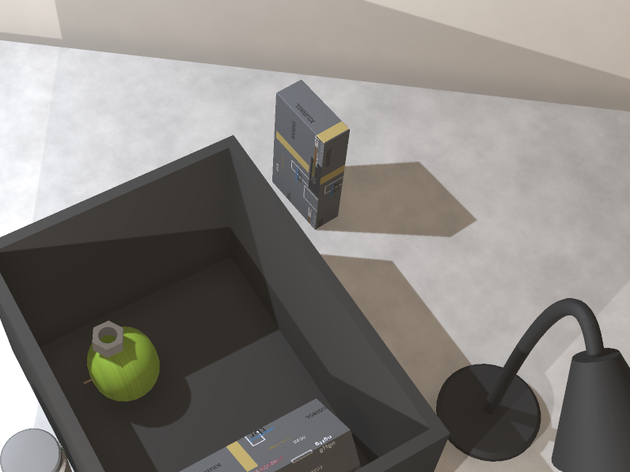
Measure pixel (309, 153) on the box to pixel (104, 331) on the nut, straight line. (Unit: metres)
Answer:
0.319 m
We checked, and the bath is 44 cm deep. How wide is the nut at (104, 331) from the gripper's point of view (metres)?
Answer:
0.032 m
